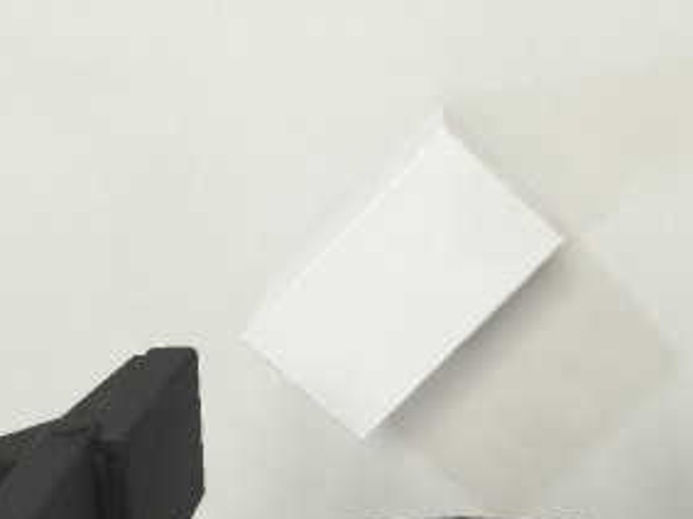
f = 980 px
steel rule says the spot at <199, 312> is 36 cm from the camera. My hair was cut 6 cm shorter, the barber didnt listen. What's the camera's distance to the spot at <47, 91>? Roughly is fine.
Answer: 34 cm
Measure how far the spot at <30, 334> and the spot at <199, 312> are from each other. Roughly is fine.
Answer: 6 cm
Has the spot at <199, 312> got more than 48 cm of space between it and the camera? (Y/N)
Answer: N
